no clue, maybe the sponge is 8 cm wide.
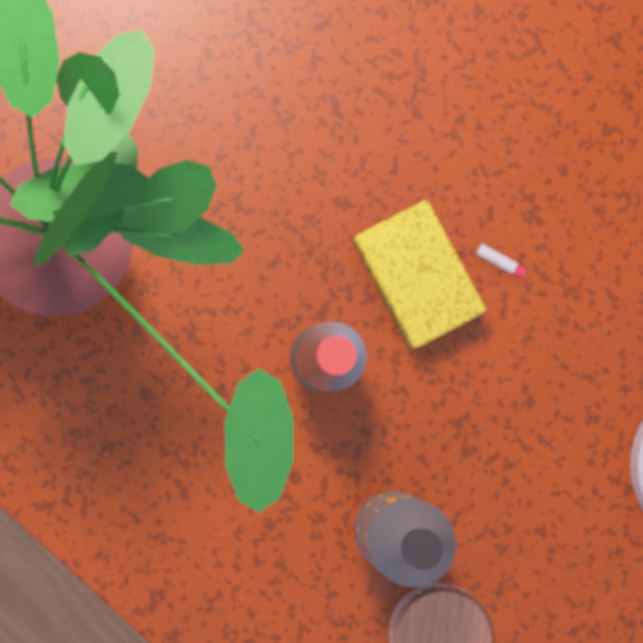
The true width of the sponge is 7 cm.
